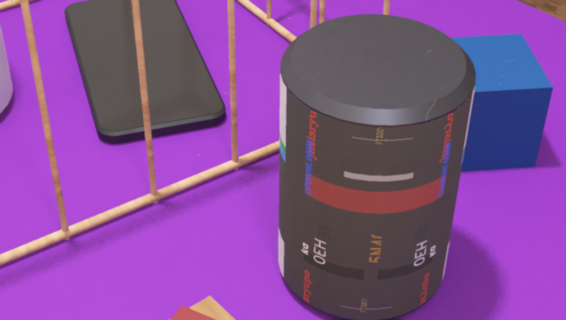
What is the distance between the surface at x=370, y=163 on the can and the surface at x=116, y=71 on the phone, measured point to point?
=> 23 centimeters
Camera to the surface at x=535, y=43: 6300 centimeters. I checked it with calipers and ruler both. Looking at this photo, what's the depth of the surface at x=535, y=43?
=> About 58 centimeters, going by the photo. Is 6300 centimeters a typo?
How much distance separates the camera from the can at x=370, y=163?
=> 35 centimeters
